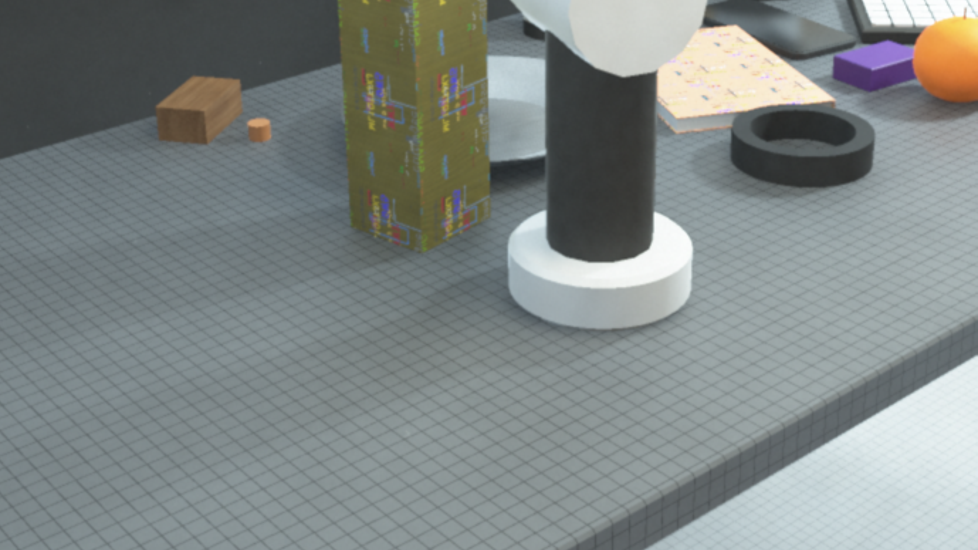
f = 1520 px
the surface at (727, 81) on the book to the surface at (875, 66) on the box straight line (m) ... 0.12
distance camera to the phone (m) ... 1.37
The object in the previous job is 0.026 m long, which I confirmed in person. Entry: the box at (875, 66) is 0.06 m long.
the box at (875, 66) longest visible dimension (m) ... 0.06
